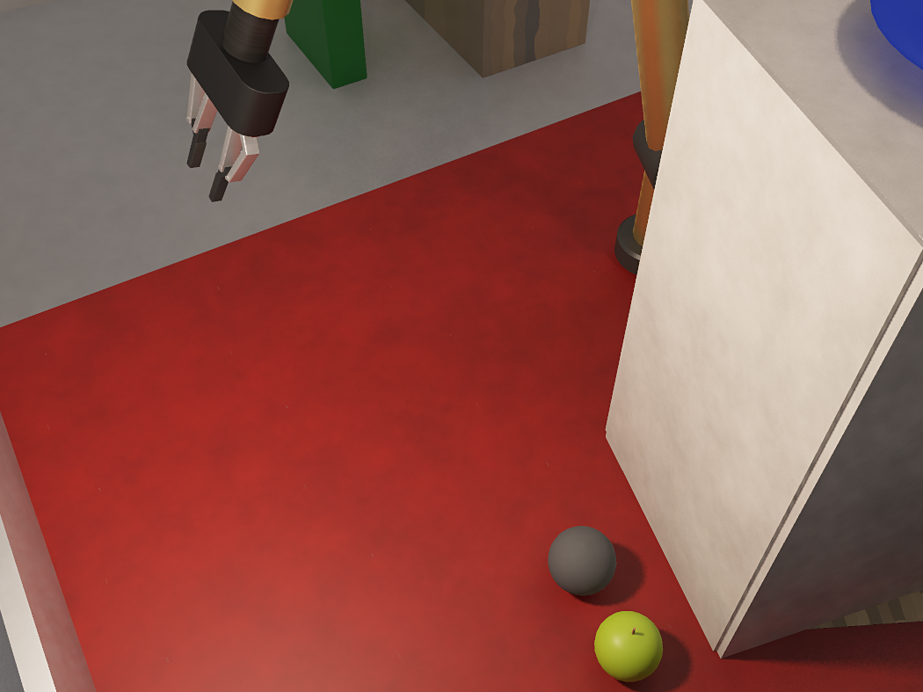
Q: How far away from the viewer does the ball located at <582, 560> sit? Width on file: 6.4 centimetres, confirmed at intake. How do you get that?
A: Real size = 6.4 cm (given)
Opposite edges: (548, 560), (615, 560)
Size in the image = 615 - 548 = 67 px
Focal length ≈ 950 px
Depth = focal length × real size / size in the image = 950 × 6.4 / 67 = 90.7 cm
